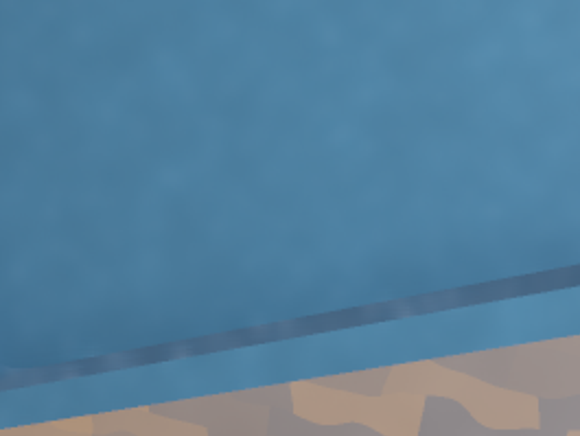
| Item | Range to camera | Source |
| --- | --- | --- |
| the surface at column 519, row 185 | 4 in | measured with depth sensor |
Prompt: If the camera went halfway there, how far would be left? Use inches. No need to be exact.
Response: 2 in

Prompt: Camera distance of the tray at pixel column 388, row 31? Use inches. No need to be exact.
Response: 4 in

